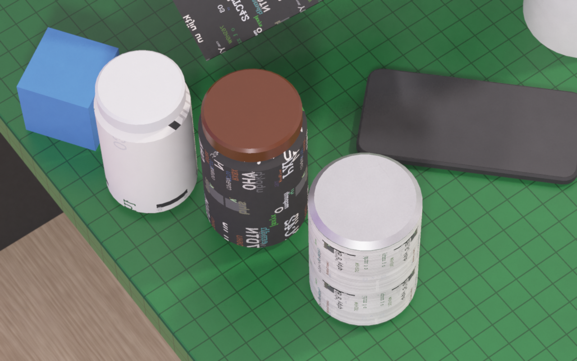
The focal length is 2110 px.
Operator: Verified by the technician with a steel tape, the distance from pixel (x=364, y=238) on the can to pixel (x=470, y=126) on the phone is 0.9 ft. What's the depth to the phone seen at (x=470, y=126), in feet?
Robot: 6.8 ft.
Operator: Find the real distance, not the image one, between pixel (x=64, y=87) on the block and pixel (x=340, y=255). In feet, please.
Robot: 1.1 ft.
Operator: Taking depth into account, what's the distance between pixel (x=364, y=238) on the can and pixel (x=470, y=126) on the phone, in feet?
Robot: 0.9 ft.
